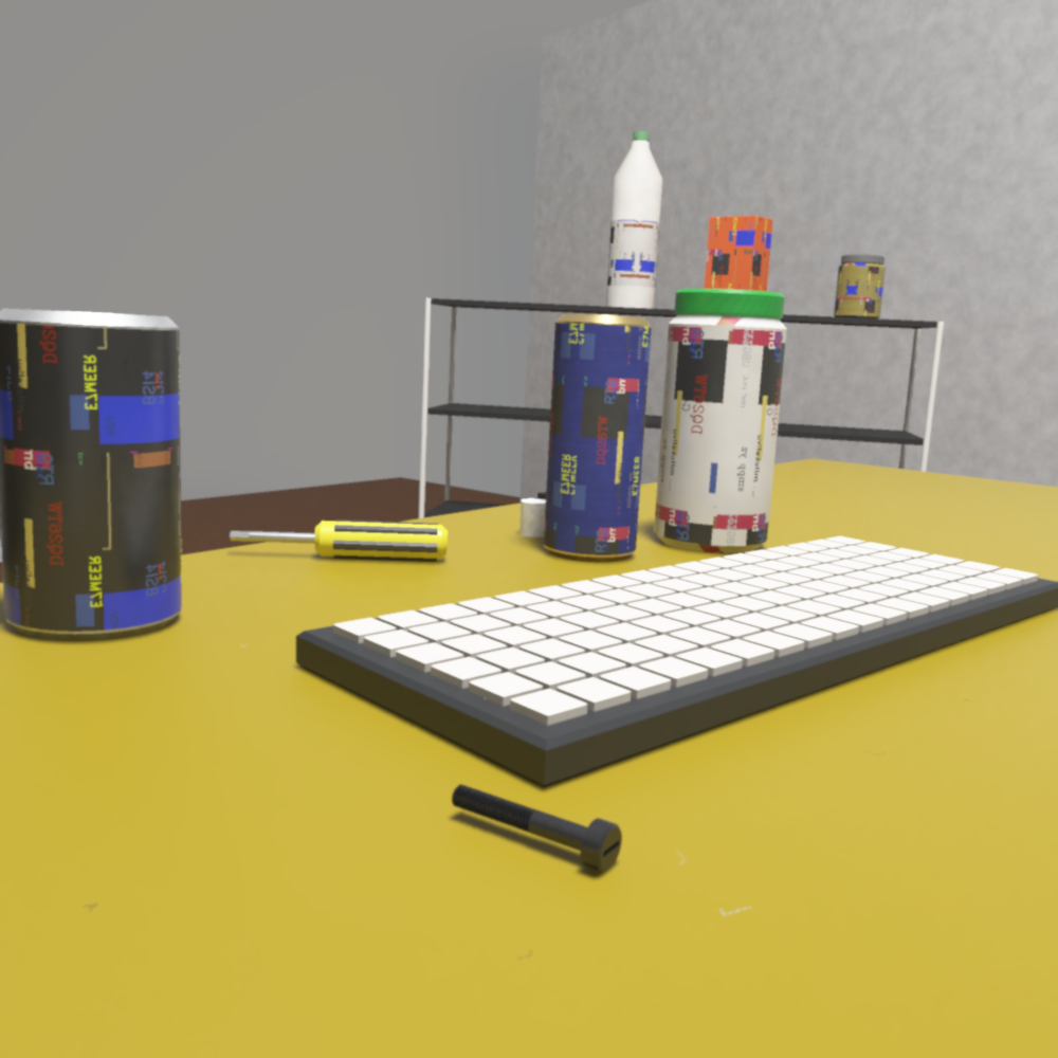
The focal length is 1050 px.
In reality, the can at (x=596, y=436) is 0.05 meters wide.
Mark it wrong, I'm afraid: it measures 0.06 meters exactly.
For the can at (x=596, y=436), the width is 0.06 meters.
